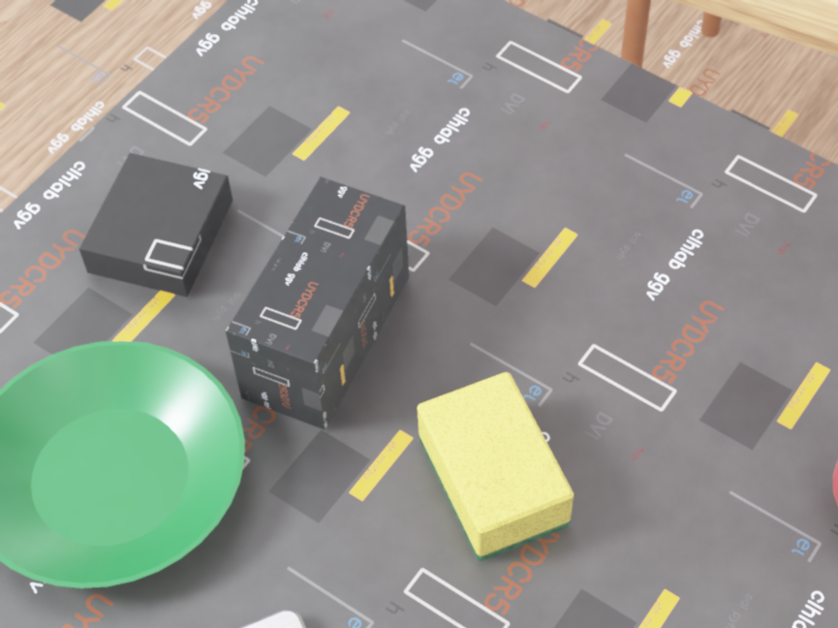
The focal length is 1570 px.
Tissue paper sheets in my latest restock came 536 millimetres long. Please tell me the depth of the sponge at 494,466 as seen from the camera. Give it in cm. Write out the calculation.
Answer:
Physical size ≈ 9.7 cm
Edges: (459, 389), (532, 540)
Size in pixels = sqrt((532 - 459)^2 + (540 - 389)^2) = 168 px
Distance from the camera = focal length * physical size / size in pixels = 1570 * 9.7 / 168 = 90.6 cm
